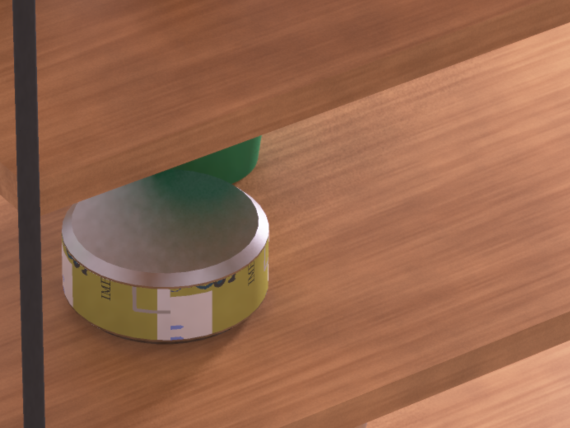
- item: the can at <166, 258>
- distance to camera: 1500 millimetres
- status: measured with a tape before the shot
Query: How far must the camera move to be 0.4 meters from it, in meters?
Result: 1.1 meters
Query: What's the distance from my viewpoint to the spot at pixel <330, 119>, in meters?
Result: approximately 1.62 meters
